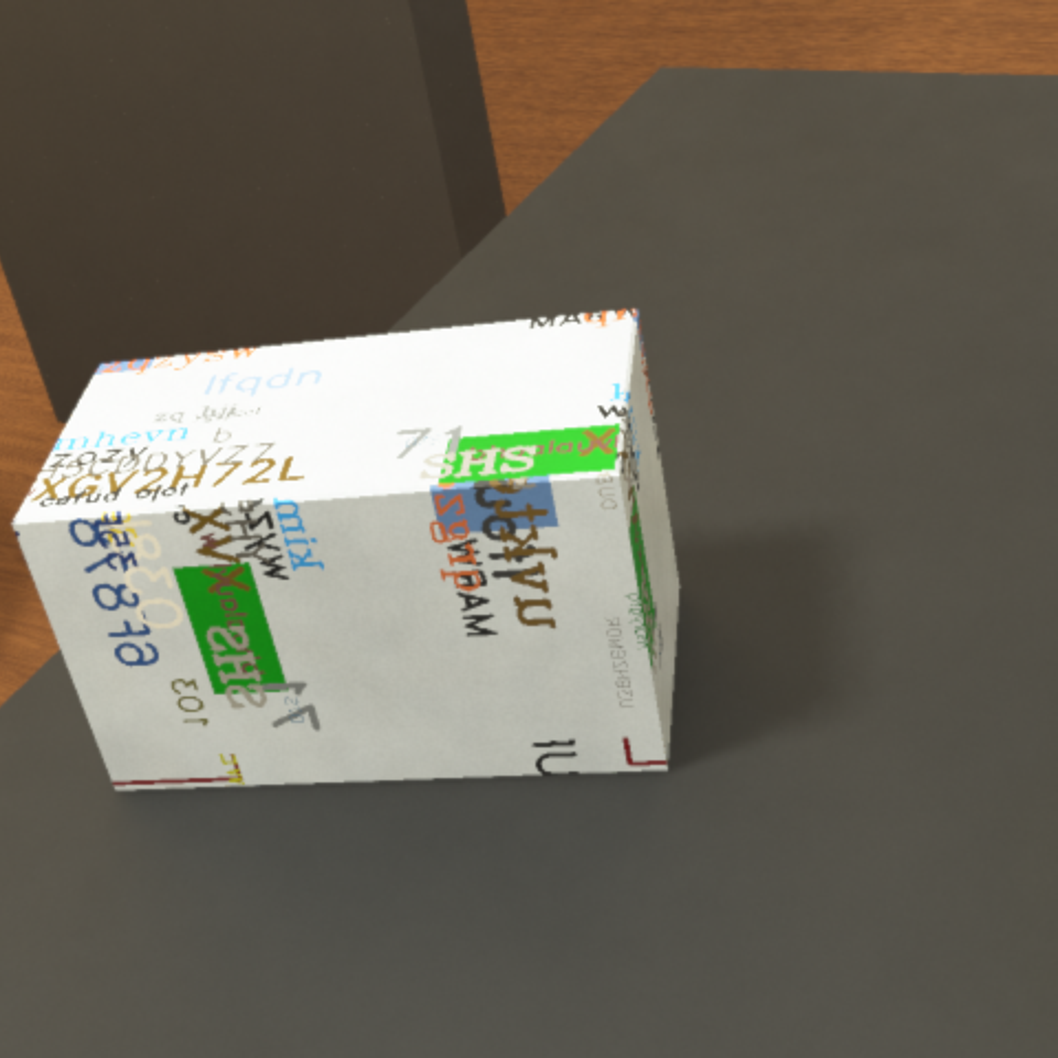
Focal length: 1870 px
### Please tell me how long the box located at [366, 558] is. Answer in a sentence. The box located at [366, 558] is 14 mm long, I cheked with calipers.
I think there's been a mix-up: it looks like 14cm, not 14 mm.

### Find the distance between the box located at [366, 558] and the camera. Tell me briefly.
37cm, roughly.

